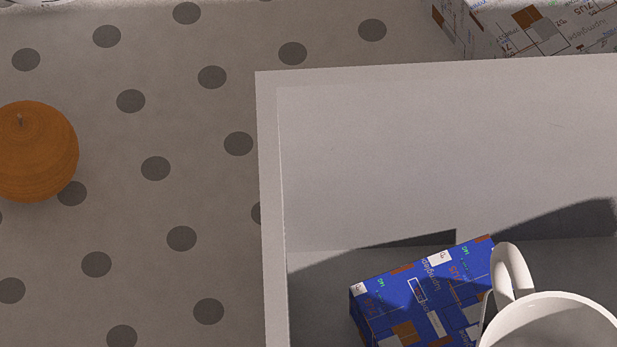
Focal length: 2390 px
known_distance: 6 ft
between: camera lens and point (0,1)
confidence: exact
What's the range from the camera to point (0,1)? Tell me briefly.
I'll go with the given 6 ft.
